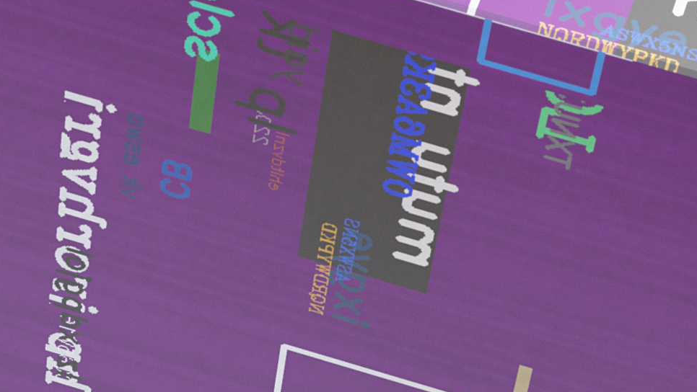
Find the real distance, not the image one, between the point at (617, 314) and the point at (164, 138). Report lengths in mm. About 80 mm.
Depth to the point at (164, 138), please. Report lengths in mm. About 558 mm.
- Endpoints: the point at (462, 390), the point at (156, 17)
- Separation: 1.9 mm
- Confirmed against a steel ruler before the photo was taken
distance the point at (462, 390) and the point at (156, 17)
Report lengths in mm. I think there's been a mix-up: it looks like 89 mm, not 1.9 mm.
